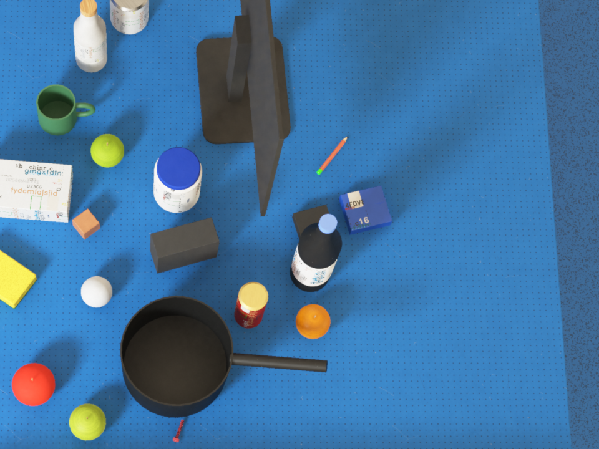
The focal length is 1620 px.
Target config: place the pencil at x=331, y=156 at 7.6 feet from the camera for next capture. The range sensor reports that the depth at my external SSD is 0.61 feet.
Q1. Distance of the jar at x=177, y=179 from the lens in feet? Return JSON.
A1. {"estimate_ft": 9.6}

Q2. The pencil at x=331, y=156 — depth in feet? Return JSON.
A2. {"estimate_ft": 10.2}

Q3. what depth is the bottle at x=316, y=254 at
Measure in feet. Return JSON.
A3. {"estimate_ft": 9.4}

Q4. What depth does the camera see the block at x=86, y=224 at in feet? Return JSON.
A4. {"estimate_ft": 9.9}

